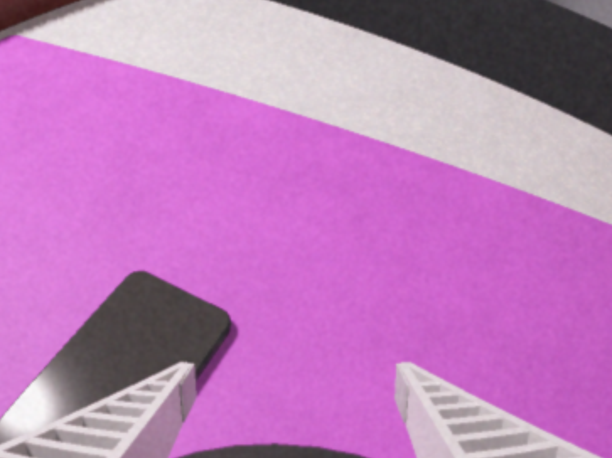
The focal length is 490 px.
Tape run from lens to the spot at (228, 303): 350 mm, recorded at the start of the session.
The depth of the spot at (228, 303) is 350 mm.
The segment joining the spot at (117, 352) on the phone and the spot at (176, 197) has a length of 165 mm.
